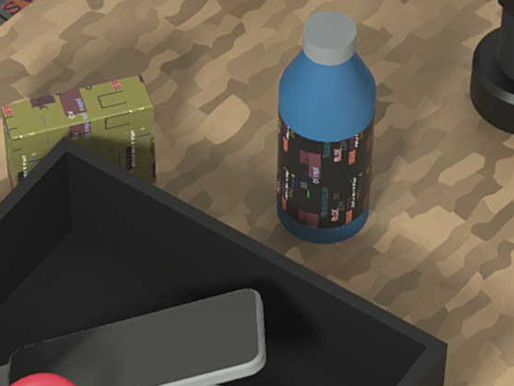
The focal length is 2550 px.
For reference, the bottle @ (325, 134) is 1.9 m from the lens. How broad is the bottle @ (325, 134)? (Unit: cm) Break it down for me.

Depth ≈ 190.0 cm (as stated)
Endpoints: (277, 125), (373, 129)
Span in pixels = sqrt((373 - 277)^2 + (129 - 125)^2) = 96 px
Actual span = depth * span in pixels / focal length = 190.0 * 96 / 2550 = 7.2 cm
